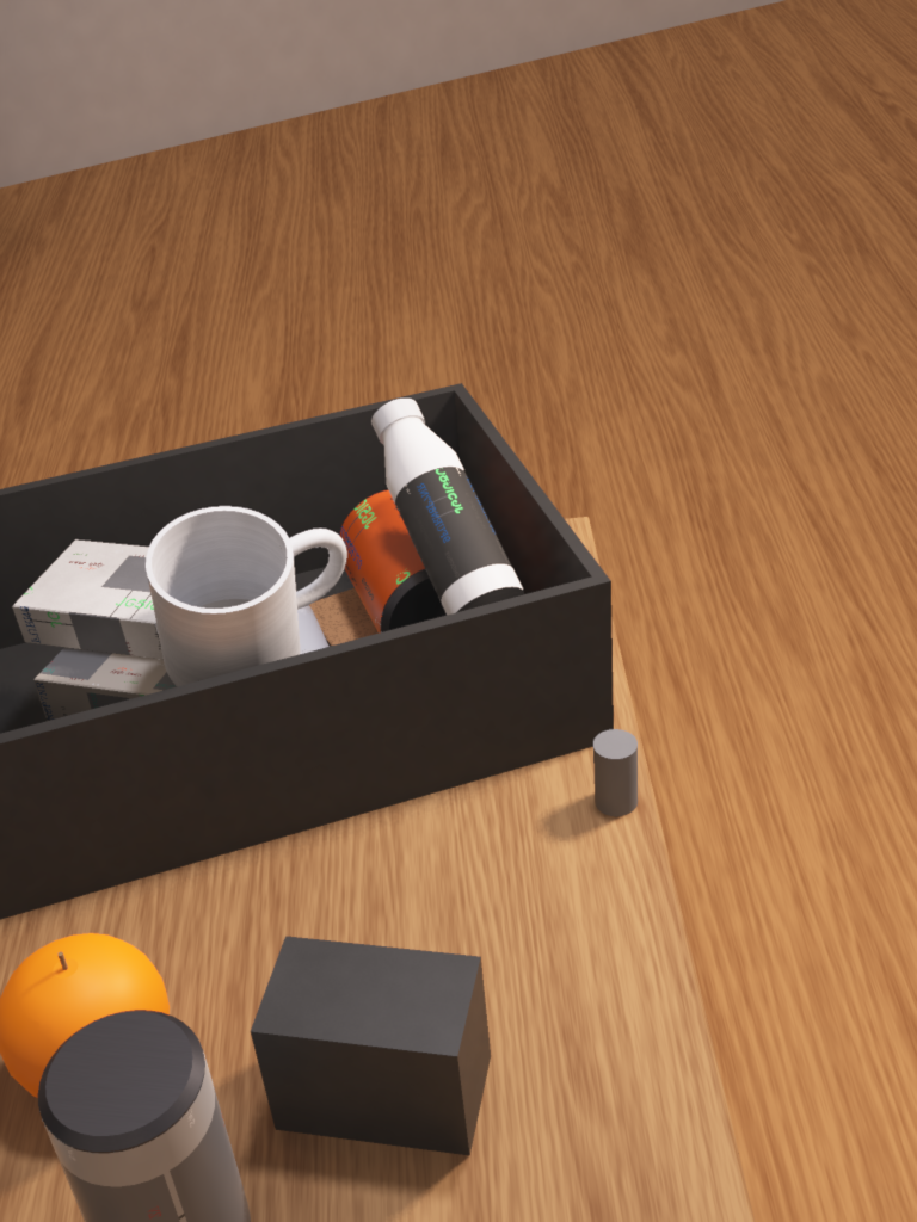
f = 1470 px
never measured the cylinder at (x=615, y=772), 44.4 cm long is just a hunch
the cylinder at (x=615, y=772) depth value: 82 cm
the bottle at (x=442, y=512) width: 4.5 cm
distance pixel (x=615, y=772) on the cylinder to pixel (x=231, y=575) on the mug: 24.8 cm
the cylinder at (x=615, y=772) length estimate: 5 cm
